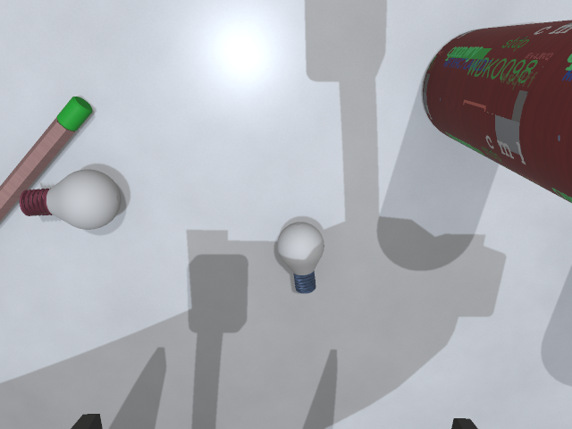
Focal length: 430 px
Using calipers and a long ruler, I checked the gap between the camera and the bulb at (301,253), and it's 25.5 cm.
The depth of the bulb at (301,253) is 25.5 cm.
